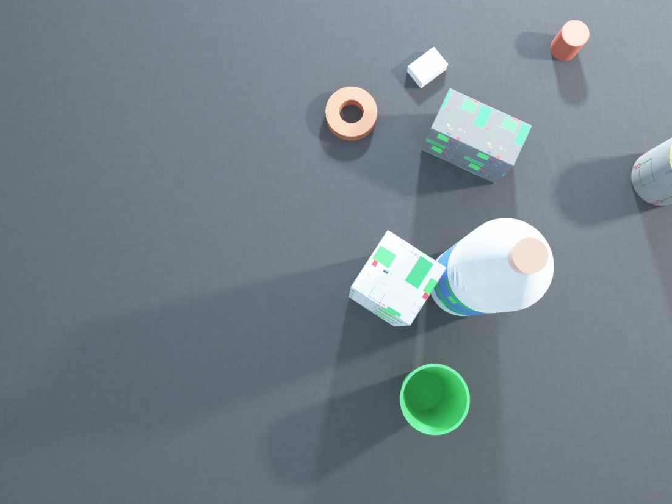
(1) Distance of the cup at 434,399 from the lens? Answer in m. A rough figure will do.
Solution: Relative to the camera, the cup at 434,399 sits at a depth of 0.83 meters.
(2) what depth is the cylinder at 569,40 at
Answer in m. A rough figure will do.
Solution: The distance between the lens and the cylinder at 569,40 is 0.84 meters.
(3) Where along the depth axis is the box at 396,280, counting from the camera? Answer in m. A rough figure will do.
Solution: Seen from the camera, the box at 396,280 lies at a depth of 0.65 meters.
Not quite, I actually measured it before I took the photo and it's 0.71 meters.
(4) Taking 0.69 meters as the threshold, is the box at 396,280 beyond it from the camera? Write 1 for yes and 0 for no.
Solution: 1
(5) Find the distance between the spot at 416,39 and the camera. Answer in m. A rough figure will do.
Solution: The camera is separated from the spot at 416,39 by 0.98 meters.
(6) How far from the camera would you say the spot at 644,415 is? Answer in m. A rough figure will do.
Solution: Measured from the camera, the spot at 644,415 is 0.91 meters away.
